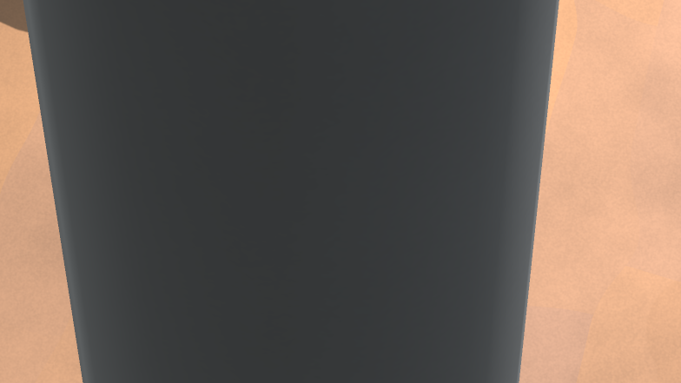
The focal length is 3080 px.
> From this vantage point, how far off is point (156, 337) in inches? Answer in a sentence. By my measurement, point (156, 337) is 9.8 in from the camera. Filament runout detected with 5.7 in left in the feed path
The camera is 9.8 in from point (156, 337).
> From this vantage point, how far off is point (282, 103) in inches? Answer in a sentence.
The depth is 8.4 in.
